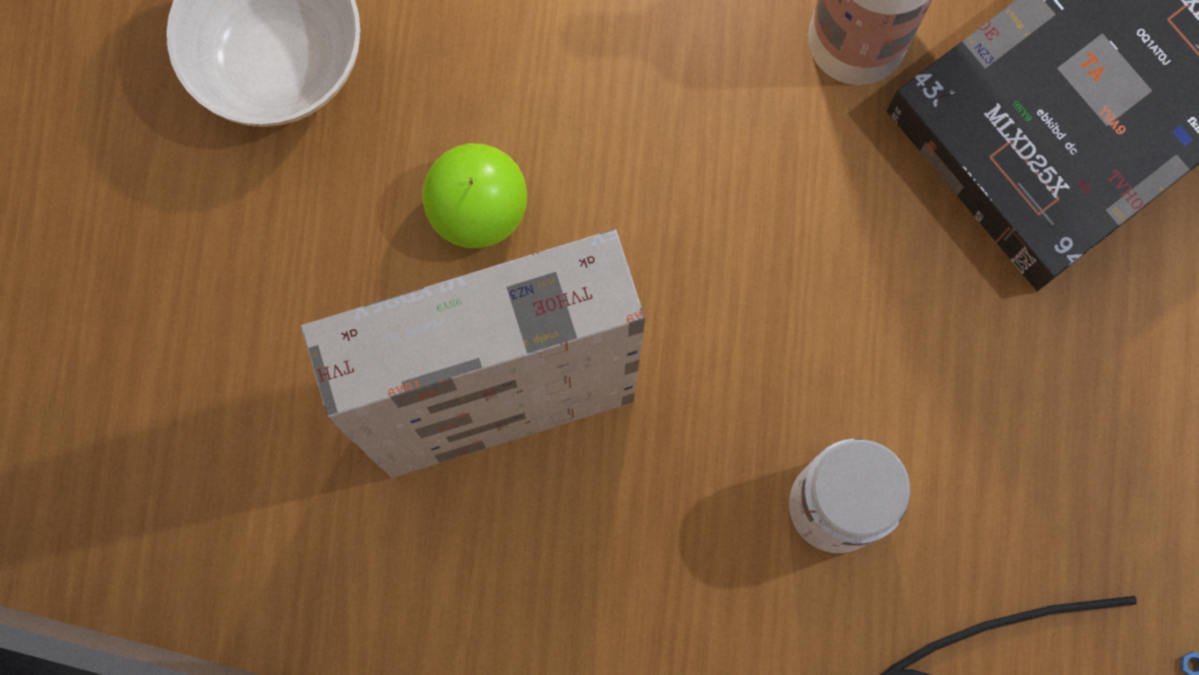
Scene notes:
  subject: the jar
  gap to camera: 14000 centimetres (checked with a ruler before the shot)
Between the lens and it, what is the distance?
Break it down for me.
14000 centimetres can't be right, so I'll go by the picture.
Physical size ≈ 6.8 cm
Endpoints: (825, 449), (872, 542)
Size in the image = √((872 - 825)² + (542 - 449)²) = 104 px
Focal length ≈ 1800 px
Depth = focal length × physical size / size in the image = 1800 × 6.8 / 104 = 117.7 cm
